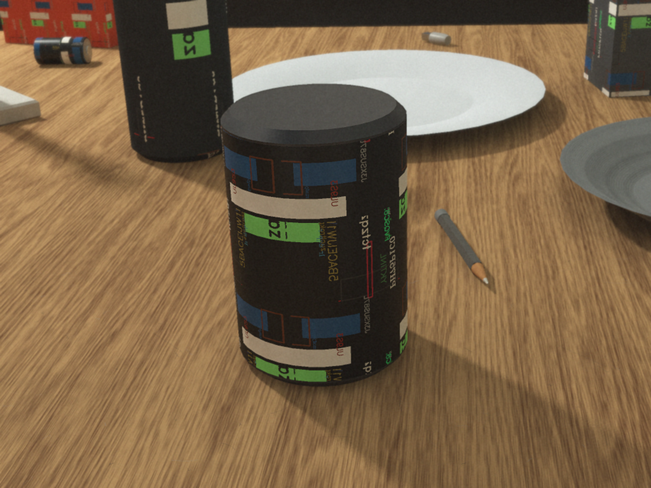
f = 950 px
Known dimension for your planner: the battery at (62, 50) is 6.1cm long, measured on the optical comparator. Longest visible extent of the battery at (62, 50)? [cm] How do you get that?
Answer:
True size = 6.1 cm (your figure)
No estimate is needed, so the answer is 6.1 cm.
